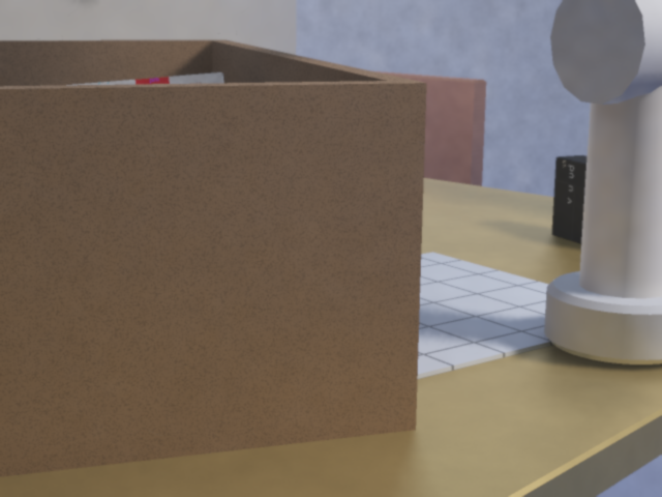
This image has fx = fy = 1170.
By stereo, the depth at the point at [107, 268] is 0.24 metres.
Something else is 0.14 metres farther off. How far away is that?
0.38 metres
